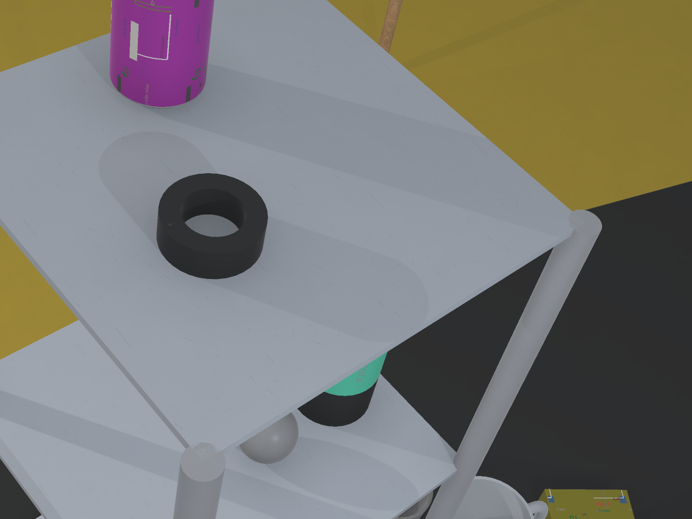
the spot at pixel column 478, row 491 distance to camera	102.1 cm
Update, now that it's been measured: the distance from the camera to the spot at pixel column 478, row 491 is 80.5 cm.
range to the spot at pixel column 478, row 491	80.5 cm
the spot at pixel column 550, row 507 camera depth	85.3 cm
